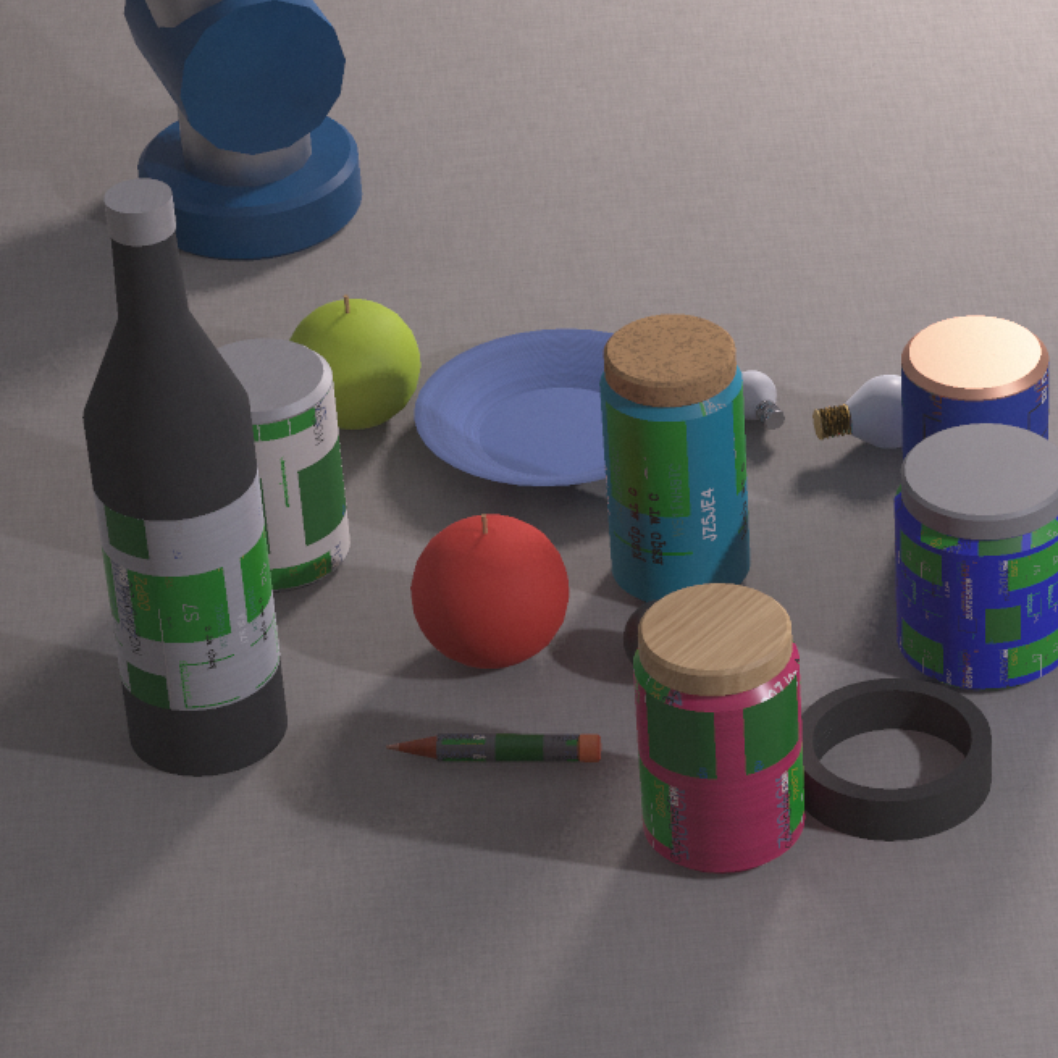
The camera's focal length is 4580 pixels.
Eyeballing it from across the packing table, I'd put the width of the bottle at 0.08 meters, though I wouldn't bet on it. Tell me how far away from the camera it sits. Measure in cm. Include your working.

Real span: about 7.5 cm
Edge pixels: (92, 488), (256, 465)
Span in pixels = sqrt((256 - 92)^2 + (488 - 465)^2) = 166 px
Depth = focal length * real span / span in pixels = 4580 * 7.5 / 166 = 206.9 cm
